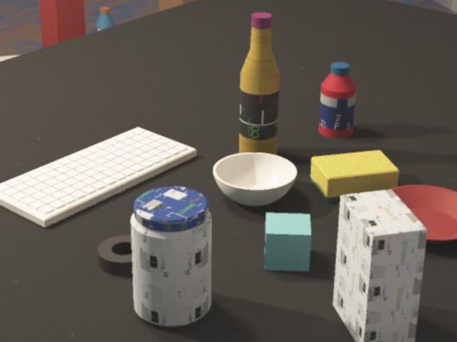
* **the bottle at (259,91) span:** 0.22m.
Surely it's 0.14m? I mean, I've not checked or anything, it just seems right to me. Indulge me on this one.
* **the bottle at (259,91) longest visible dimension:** 0.22m.
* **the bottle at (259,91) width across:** 0.06m.
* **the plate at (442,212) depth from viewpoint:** 1.31m.
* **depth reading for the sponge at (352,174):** 1.33m.
